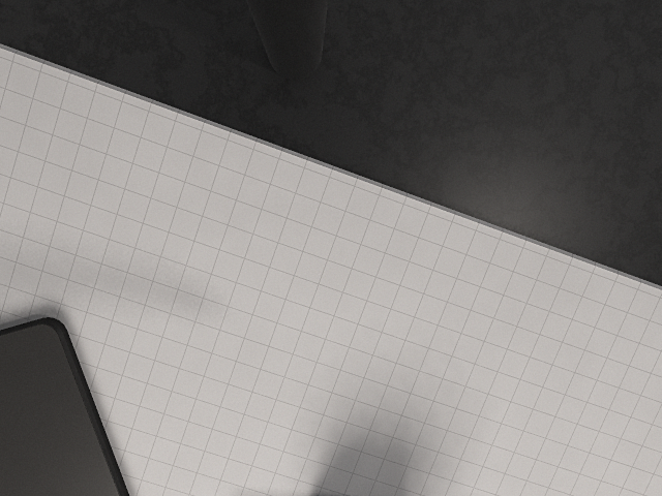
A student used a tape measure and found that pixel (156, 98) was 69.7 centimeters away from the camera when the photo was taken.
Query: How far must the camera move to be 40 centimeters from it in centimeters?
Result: That comes to 29.7 centimeters.
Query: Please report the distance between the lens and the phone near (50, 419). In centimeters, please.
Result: 22.4 centimeters.
